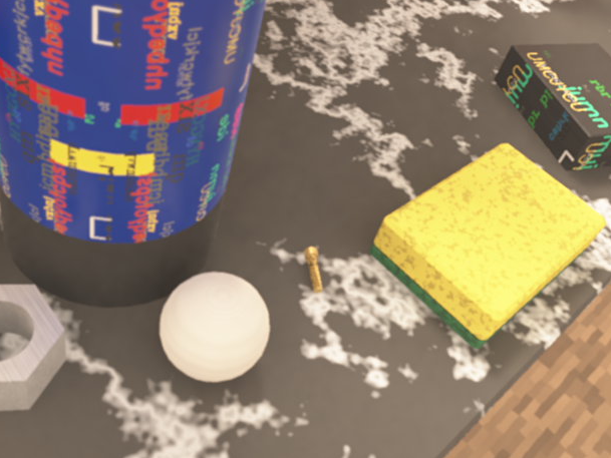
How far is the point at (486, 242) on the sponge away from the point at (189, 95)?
16.3 cm
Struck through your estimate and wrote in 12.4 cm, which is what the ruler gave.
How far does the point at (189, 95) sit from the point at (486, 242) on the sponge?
12.4 cm
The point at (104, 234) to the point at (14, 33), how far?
5.8 cm
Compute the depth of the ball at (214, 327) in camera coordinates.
18.2 cm
